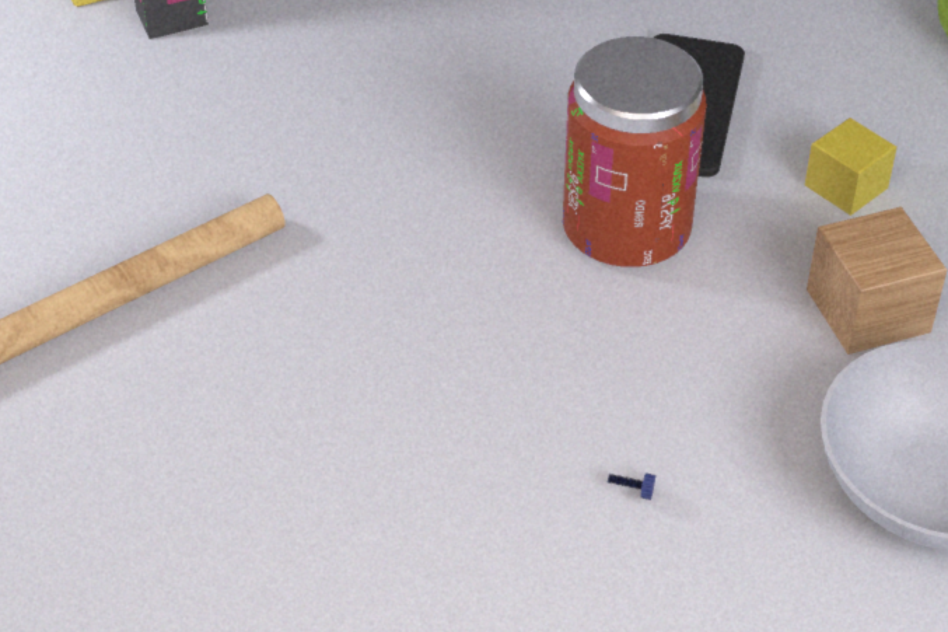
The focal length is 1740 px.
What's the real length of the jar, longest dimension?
14.6 centimetres
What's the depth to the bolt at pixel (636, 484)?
98.4 centimetres
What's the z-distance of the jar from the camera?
104.5 centimetres
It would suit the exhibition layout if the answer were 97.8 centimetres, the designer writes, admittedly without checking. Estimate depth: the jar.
104.5 centimetres
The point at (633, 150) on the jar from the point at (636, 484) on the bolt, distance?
19.8 centimetres
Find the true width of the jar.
8.2 centimetres
